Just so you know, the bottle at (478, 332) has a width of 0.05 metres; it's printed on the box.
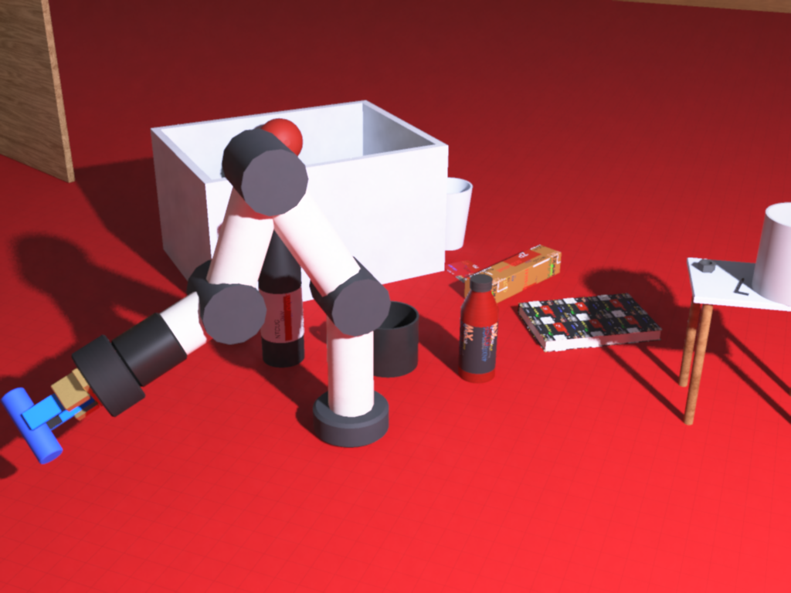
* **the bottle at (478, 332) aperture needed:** 0.05 metres
